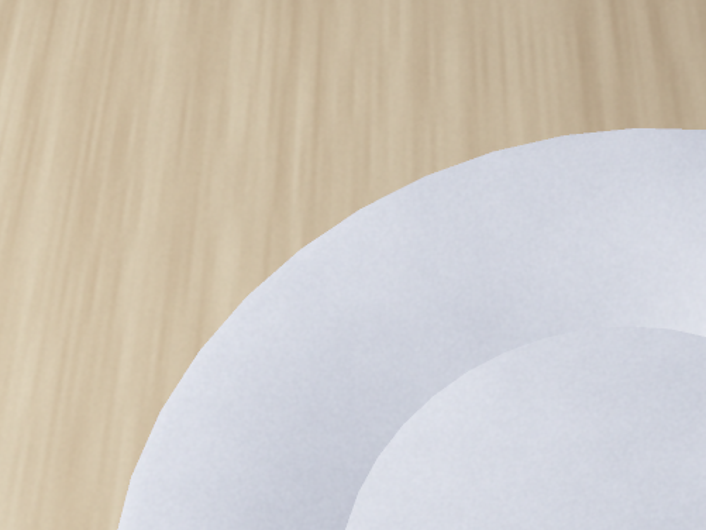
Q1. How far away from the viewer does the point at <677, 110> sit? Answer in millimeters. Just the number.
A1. 334

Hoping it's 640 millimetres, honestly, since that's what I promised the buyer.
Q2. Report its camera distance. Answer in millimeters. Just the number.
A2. 334

